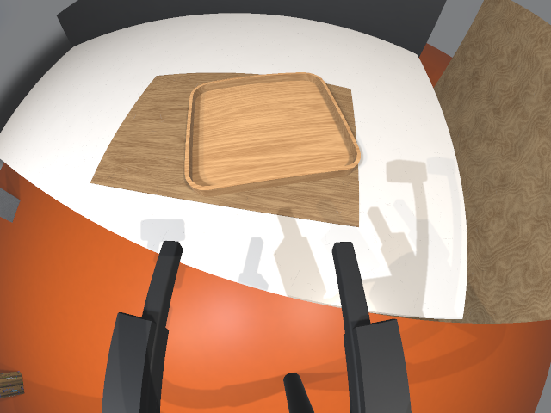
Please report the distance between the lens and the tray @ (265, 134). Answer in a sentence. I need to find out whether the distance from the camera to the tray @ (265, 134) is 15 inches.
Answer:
The tray @ (265, 134) sits 11.8 inches from the camera.
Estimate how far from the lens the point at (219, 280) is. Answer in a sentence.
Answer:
The point at (219, 280) sits 41.1 inches from the camera.
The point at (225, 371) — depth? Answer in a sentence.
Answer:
The distance between the lens and the point at (225, 371) is 33.8 inches.
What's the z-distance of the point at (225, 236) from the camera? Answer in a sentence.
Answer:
Along the camera's viewing axis, the point at (225, 236) is 9.7 inches out.
